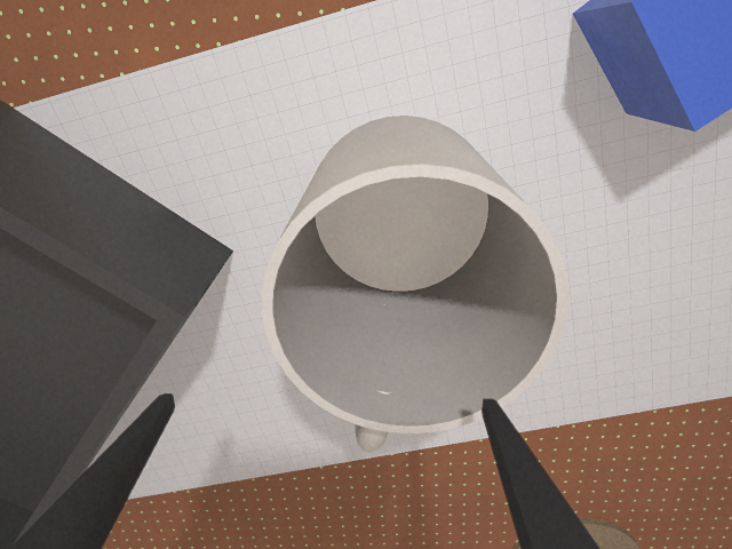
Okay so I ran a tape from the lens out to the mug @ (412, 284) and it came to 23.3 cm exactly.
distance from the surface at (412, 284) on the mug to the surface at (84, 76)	16.7 cm
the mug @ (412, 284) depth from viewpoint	23.3 cm
